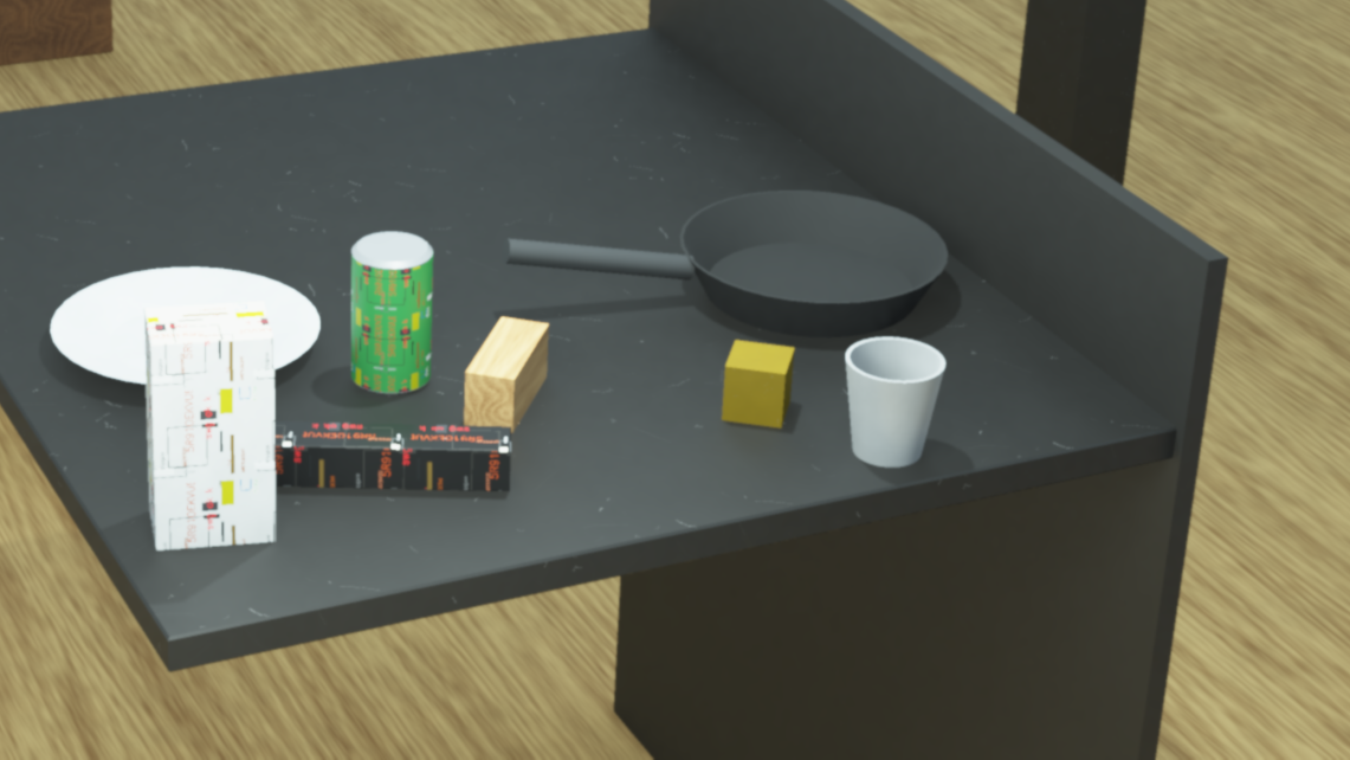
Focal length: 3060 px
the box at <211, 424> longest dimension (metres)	0.18
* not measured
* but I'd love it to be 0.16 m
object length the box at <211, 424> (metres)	0.18
